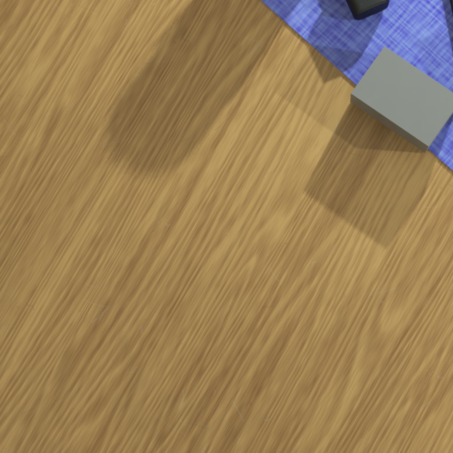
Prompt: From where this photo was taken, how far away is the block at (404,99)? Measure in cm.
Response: It's about 89.3 cm away.

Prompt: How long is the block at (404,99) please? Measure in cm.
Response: Around 7.9 cm, longest side.

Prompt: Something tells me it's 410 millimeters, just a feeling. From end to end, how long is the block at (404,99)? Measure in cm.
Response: It measures roughly 7.9 cm.

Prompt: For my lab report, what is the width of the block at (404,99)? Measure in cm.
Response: About 5.4 cm.

